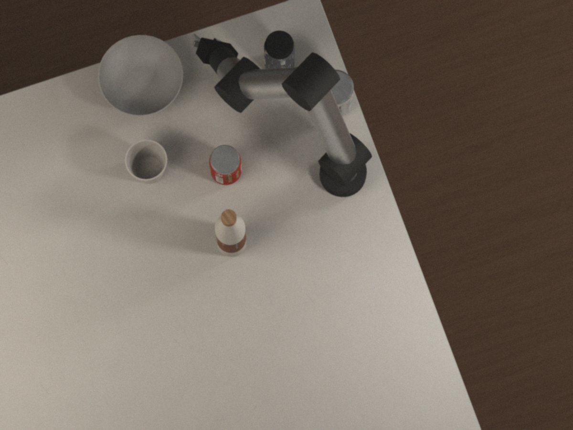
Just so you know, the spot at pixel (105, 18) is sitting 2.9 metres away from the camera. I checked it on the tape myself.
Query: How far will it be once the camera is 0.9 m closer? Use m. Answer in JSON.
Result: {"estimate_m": 2}
